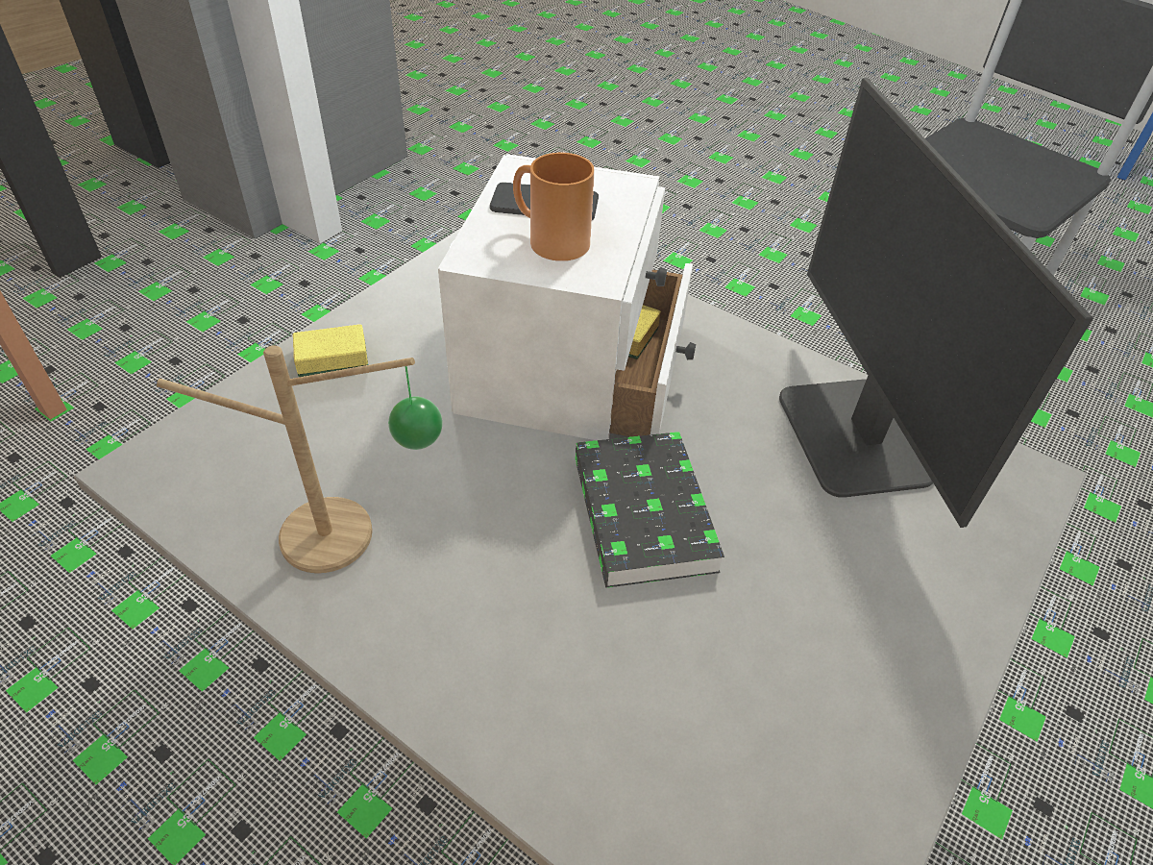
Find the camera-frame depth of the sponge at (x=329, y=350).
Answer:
1.289m
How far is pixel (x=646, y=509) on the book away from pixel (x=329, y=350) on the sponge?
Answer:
0.554m
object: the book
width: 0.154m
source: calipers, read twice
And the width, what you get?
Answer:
0.154m
